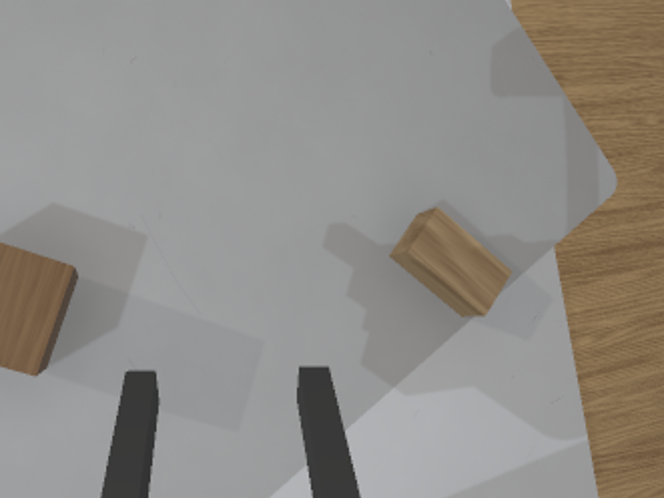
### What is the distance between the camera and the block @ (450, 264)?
33.8 centimeters

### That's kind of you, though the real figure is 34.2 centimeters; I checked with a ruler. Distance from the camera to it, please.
34.2 centimeters

